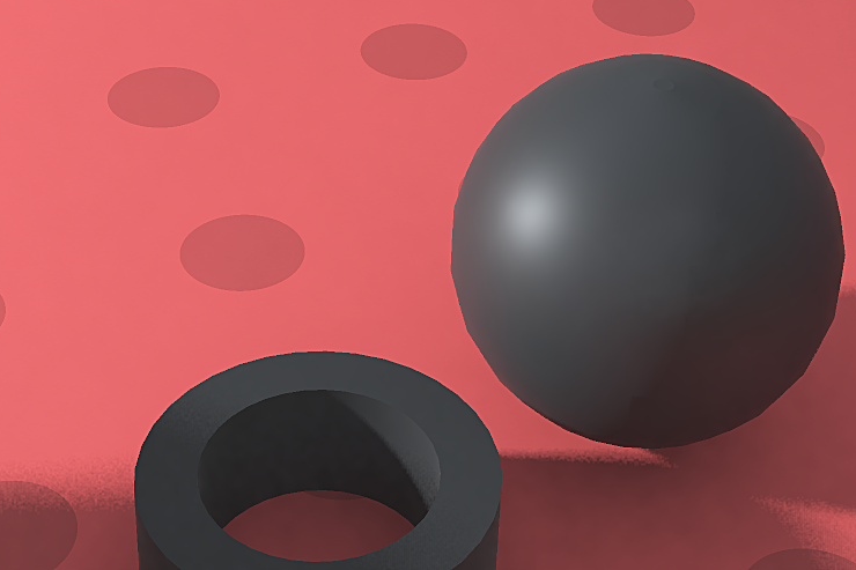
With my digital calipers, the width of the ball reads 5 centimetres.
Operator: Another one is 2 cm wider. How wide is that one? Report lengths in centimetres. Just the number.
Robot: 7
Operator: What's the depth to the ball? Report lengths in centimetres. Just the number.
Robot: 23.7
